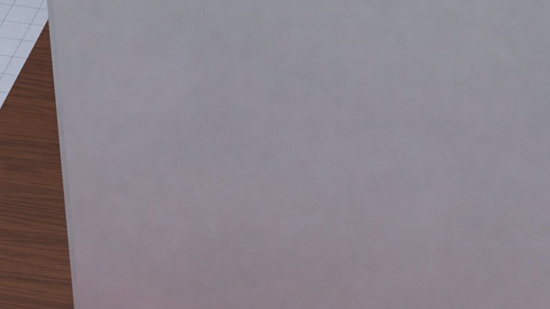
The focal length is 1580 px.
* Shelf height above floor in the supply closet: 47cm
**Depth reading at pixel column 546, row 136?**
60.6cm

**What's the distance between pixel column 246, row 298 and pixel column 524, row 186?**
13.8cm

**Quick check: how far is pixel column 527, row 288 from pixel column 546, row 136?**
8.2cm

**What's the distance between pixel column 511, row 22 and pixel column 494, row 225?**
10cm

